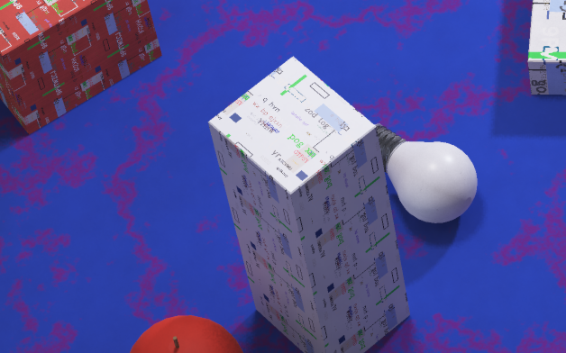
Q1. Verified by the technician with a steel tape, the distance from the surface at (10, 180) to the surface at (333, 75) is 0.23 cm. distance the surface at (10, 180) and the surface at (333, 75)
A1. I think there's been a mix-up: it looks like 0.23 metres, not 0.23 cm.

